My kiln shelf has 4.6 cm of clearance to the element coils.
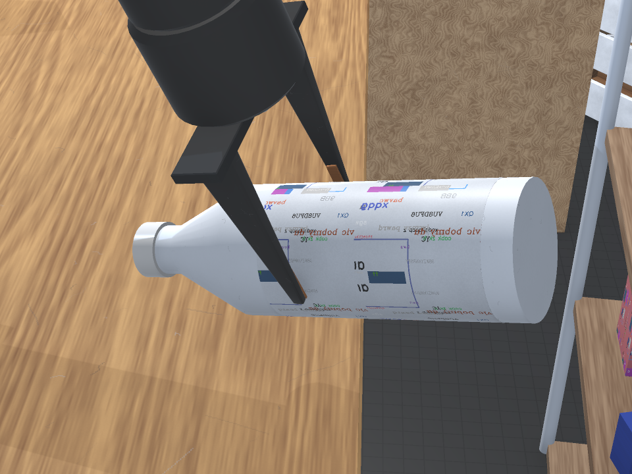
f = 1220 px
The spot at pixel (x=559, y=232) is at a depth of 228.6 cm.
